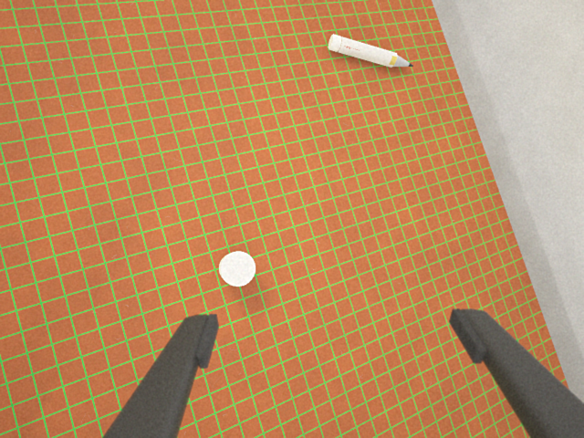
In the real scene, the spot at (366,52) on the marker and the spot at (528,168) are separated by 34.3cm, point to point.
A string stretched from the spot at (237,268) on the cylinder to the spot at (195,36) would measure 28.5cm.
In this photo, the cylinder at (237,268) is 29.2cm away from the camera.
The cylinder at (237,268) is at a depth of 29.2cm.
